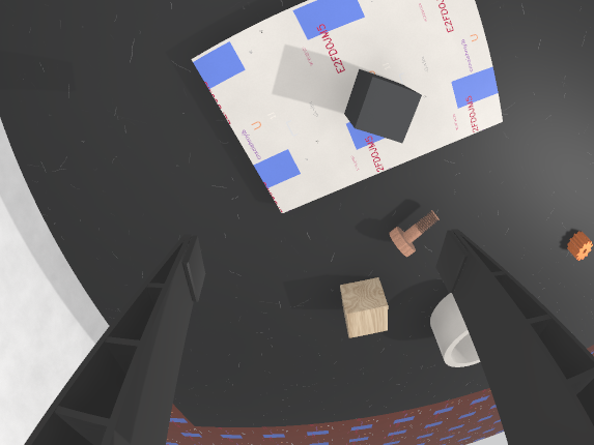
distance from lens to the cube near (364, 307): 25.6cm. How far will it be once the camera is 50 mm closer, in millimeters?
206

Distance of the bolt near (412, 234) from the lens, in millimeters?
236

